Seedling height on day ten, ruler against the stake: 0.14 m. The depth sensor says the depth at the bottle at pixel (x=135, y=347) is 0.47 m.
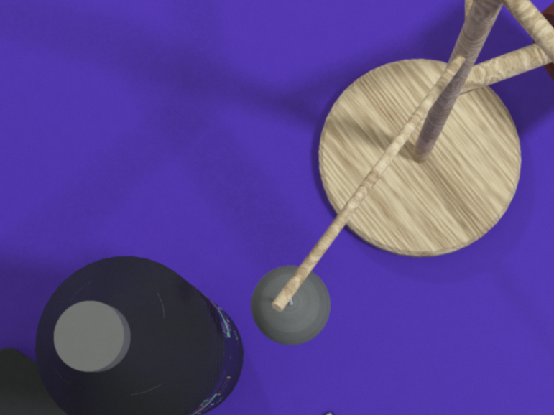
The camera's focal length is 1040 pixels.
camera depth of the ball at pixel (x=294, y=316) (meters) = 0.502
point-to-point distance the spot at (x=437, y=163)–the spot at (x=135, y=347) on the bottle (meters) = 0.351
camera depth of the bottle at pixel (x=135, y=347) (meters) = 0.47
